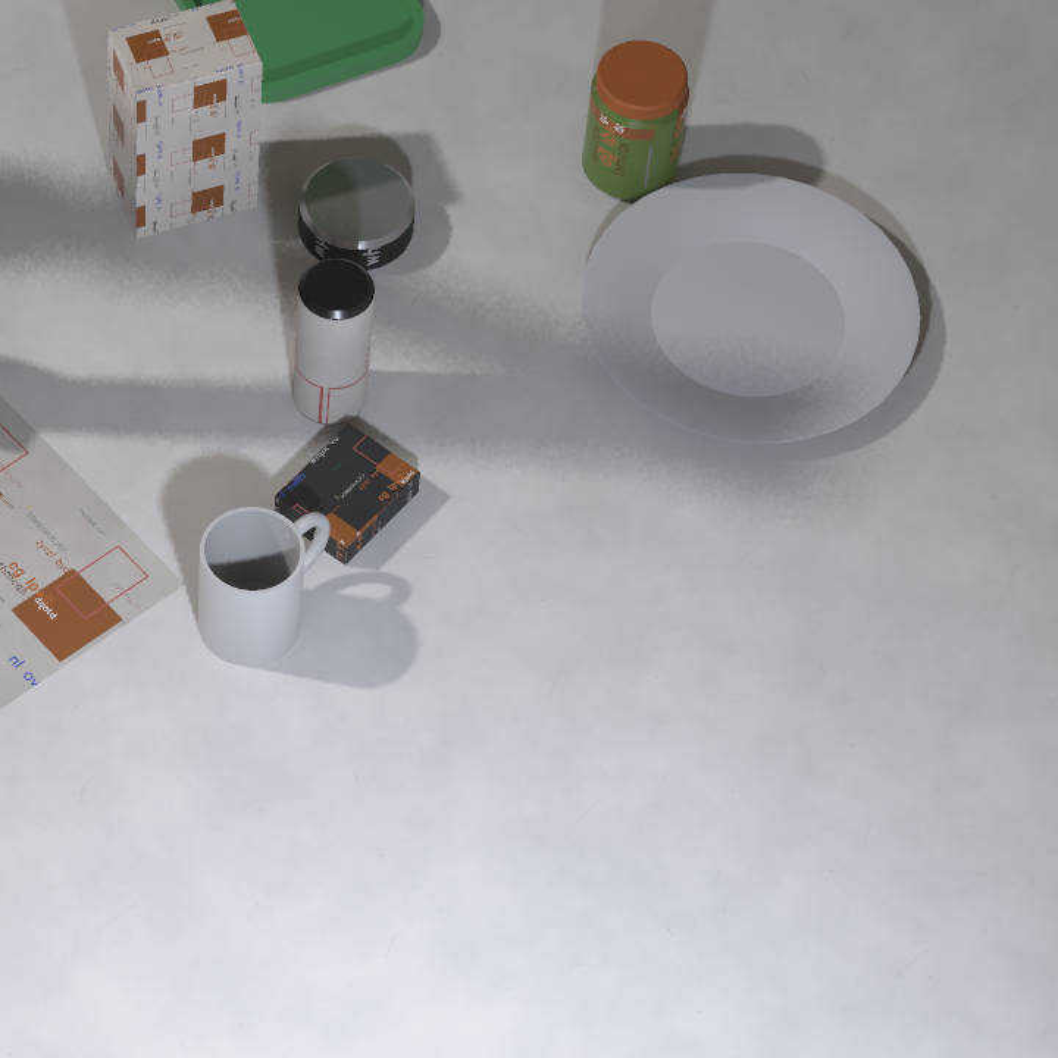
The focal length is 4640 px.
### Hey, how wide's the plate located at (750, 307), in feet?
0.8 feet.

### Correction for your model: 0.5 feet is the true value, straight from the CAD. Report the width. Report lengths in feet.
0.5 feet.

